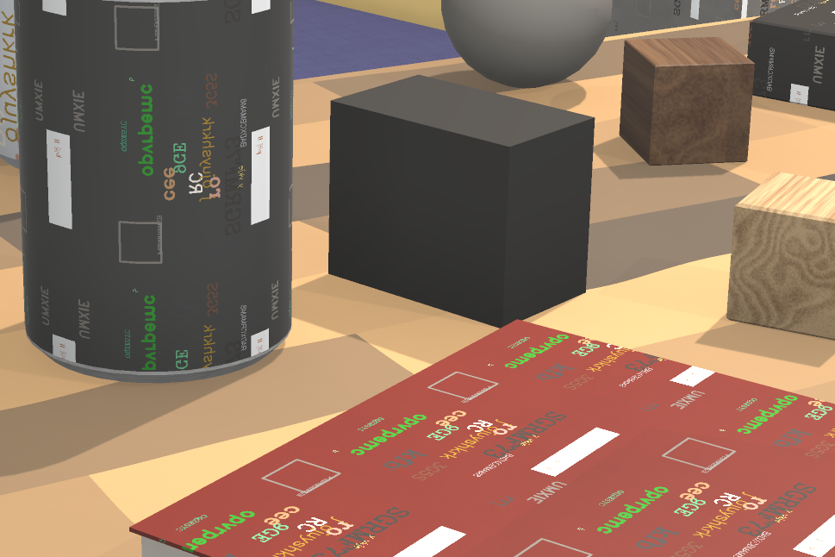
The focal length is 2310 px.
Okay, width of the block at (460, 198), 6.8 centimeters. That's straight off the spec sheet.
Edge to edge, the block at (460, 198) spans 6.8 centimeters.
